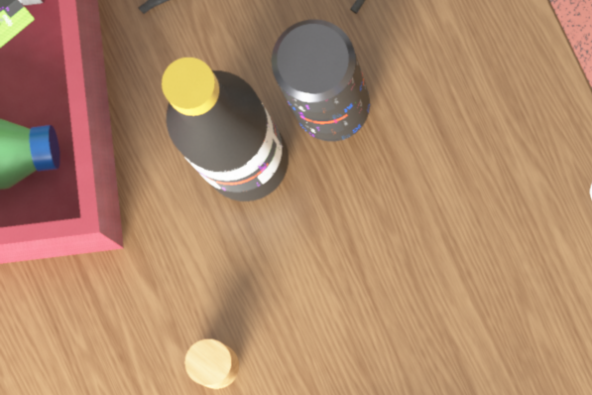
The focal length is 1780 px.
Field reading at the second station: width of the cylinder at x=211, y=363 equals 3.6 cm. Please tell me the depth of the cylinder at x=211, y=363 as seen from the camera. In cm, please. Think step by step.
True size: about 3.6 cm, as given
Edge pixels: (187, 352), (235, 375)
Size in pixels = sqrt((235 - 187)^2 + (375 - 352)^2) = 53 px
Distance = focal length * true size / size in pixels = 1780 * 3.6 / 53 = 120.9 cm
